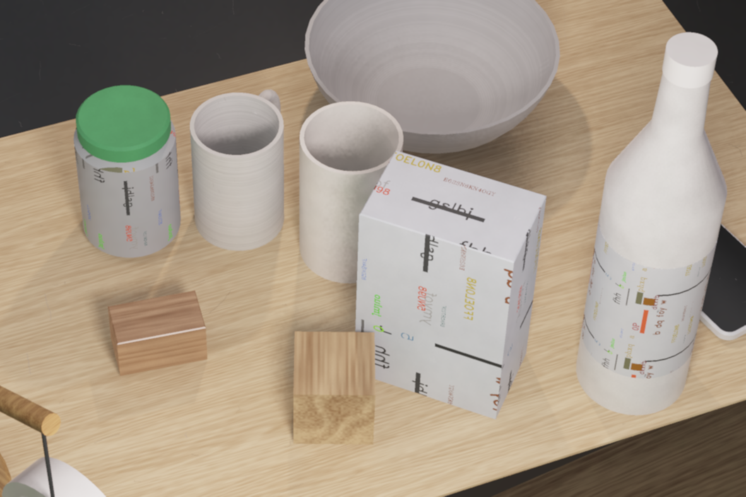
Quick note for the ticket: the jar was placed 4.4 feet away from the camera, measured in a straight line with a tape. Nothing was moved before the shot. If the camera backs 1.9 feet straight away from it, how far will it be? 6.3 feet
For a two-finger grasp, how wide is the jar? 0.2 feet
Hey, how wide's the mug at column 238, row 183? 0.2 feet
